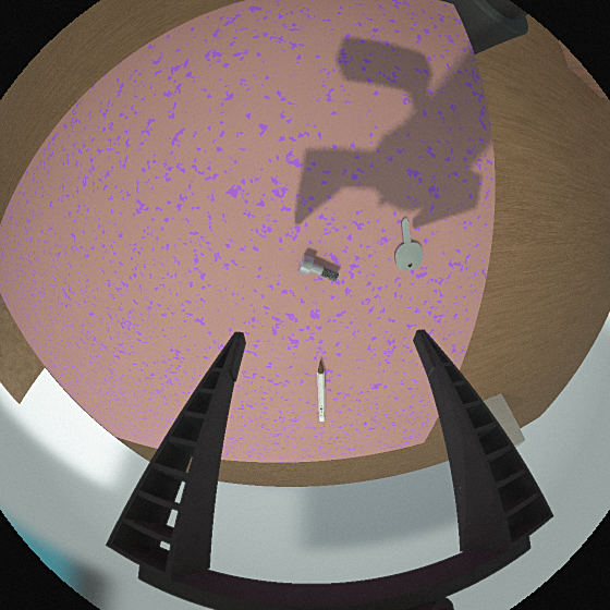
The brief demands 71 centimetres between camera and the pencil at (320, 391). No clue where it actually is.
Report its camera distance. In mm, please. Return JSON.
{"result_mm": 262}

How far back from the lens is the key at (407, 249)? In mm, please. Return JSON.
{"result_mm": 170}

